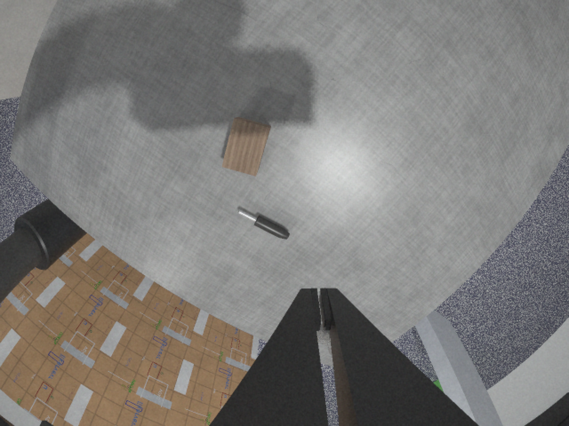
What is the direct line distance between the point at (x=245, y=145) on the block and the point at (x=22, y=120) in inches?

about 12 inches

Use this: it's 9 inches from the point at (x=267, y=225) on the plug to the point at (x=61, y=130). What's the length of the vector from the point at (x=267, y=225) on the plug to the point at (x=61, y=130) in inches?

9 inches

